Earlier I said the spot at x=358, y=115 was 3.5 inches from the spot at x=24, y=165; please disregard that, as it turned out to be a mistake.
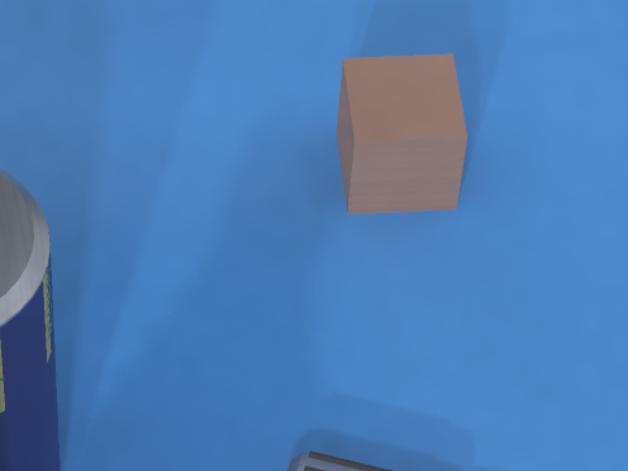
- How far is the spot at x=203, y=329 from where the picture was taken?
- around 32 inches
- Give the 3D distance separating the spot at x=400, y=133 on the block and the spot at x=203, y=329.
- around 3.4 inches
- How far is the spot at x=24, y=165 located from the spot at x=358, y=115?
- around 4.4 inches
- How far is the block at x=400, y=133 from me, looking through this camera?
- around 32.3 inches
